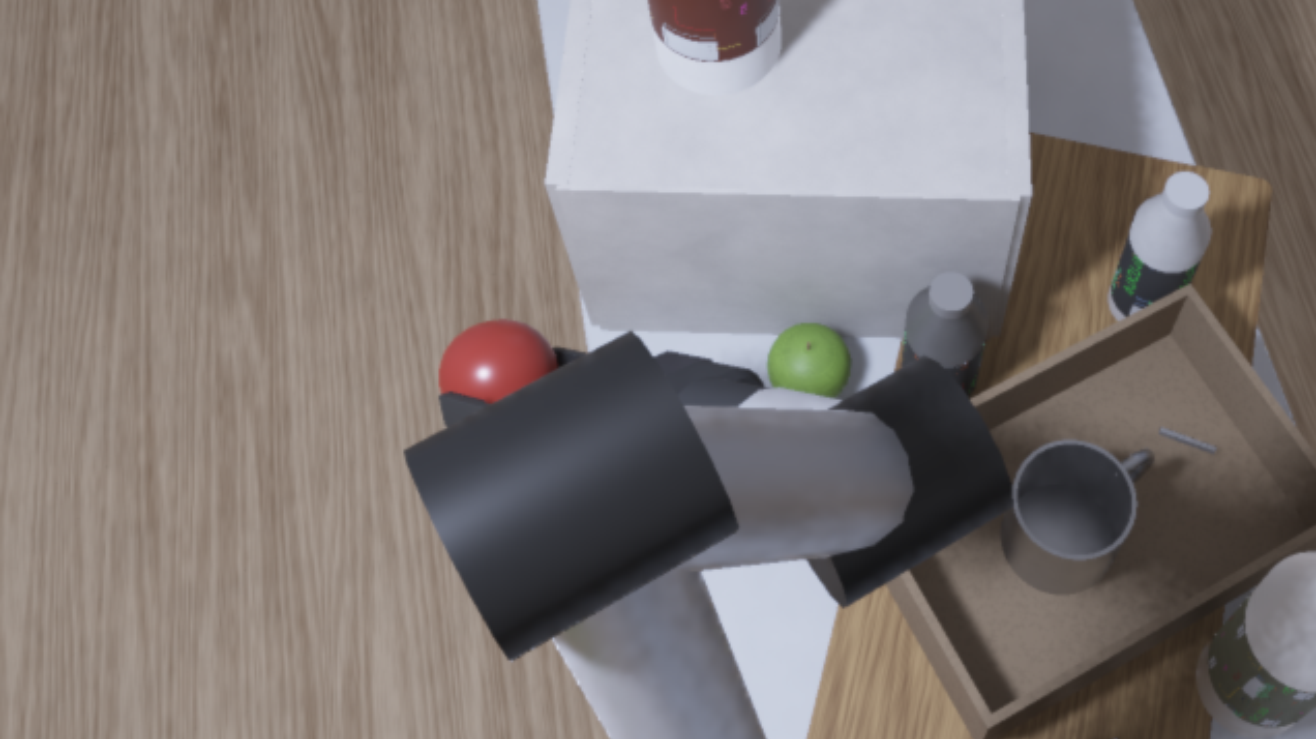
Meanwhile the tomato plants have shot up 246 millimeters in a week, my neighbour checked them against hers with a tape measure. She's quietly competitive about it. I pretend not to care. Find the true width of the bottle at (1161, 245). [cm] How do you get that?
Depth ≈ 111.3 cm
Endpoints: (1128, 236), (1199, 263)
Apparent size = √((1199 − 1128)² + (263 − 236)²) = 76 px
Focal length ≈ 1540 px
True size = depth × apparent size ÷ focal length = 111.3 × 76 ÷ 1540 = 5.5 cm
